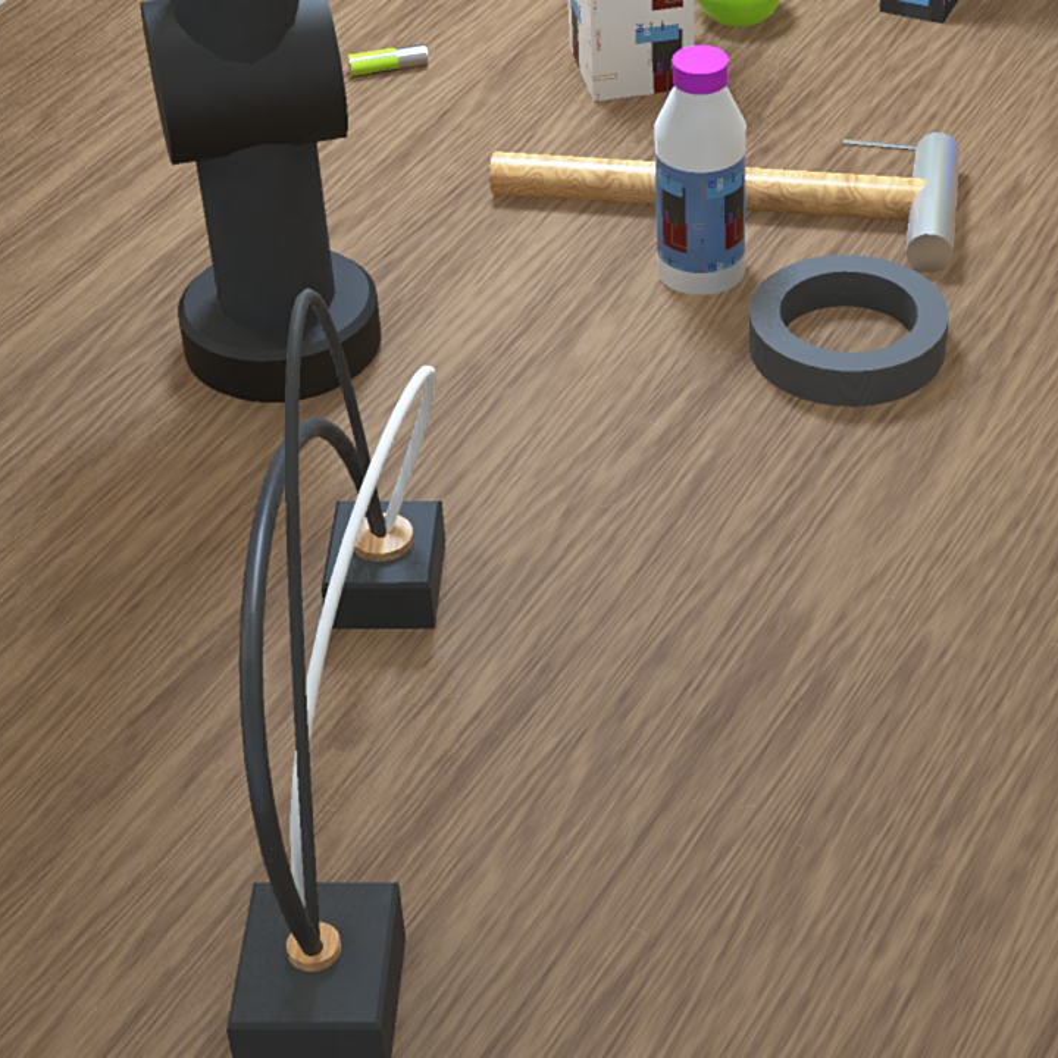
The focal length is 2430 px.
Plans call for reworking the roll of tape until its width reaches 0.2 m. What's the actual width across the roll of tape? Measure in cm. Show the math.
Depth ≈ 131.7 cm
Edges: (750, 330), (947, 330)
Size in pixels = 947 - 750 = 197 px
Real size = depth * size in pixels / focal length = 131.7 * 197 / 2430 = 10.7 cm
